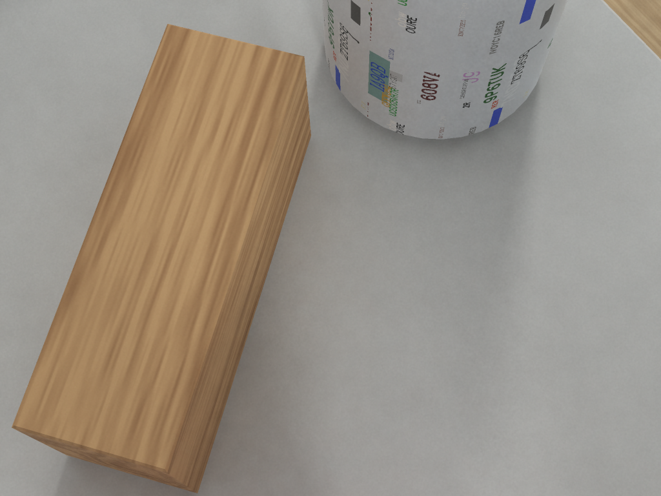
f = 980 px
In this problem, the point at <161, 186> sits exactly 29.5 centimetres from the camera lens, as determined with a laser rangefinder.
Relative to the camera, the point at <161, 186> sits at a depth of 29.5 centimetres.
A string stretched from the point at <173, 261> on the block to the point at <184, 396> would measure 4 centimetres.
